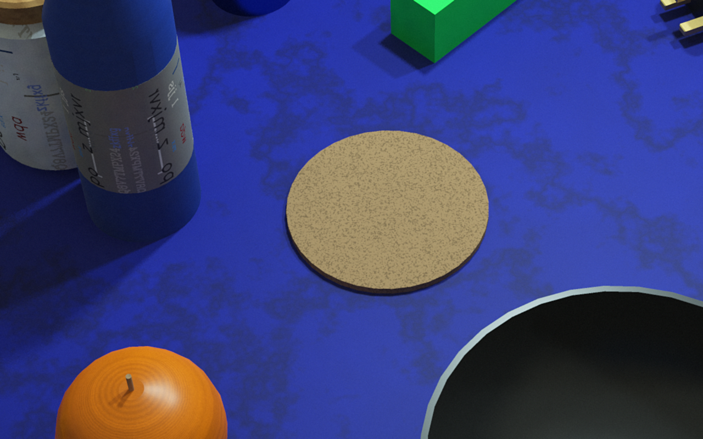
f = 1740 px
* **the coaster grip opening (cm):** 10.4
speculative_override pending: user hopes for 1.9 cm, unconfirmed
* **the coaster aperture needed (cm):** 10.4
